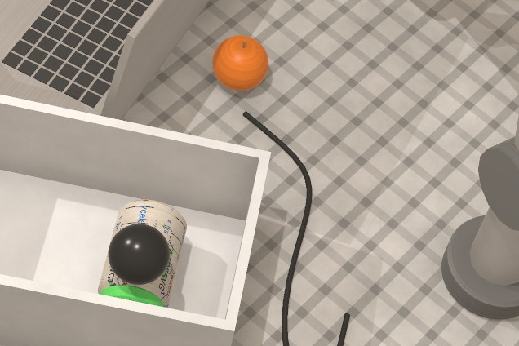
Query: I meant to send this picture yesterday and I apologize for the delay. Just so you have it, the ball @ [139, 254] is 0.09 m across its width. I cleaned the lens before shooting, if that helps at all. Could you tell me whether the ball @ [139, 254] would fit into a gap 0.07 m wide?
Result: No
